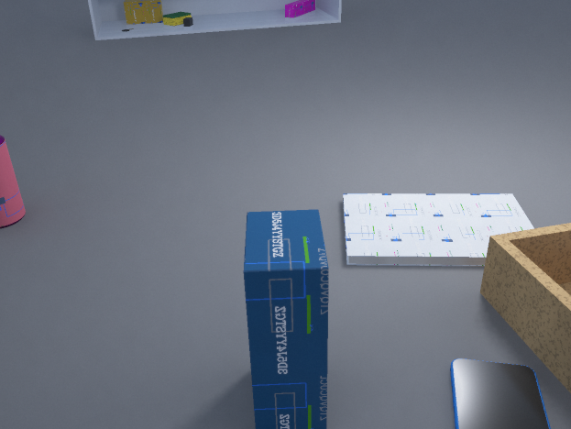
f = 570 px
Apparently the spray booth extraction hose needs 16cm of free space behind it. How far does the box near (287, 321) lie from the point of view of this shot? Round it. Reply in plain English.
About 41cm.

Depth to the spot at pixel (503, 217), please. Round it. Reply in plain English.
About 76cm from the camera.

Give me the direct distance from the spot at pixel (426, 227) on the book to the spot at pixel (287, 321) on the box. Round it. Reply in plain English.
Looks like 38cm.

